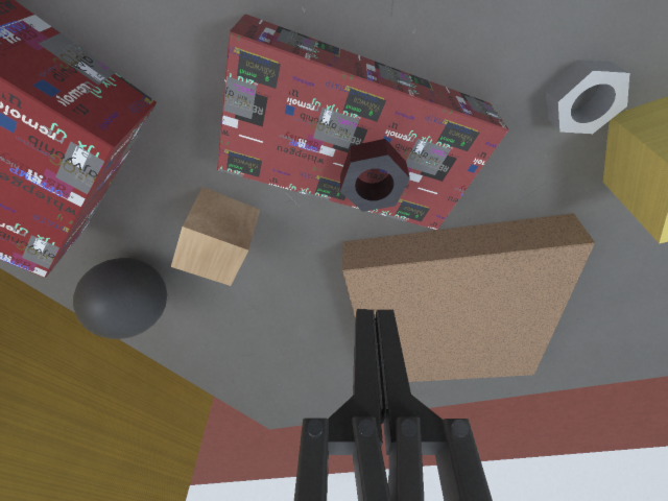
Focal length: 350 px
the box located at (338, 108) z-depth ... 171mm
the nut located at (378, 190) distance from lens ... 195mm
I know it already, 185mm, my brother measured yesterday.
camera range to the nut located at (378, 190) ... 185mm
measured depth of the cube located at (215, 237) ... 213mm
